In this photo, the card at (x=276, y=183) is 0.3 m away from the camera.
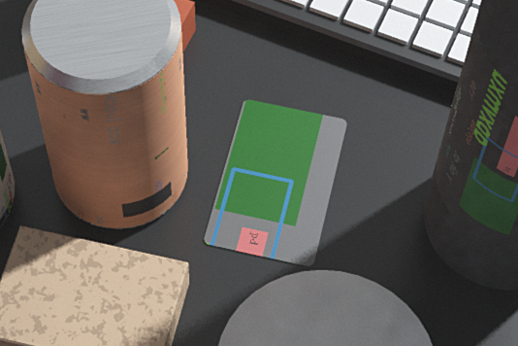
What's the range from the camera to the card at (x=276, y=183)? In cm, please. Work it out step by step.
Distance = 30.0 cm (from the question)
Answer: 30.0 cm
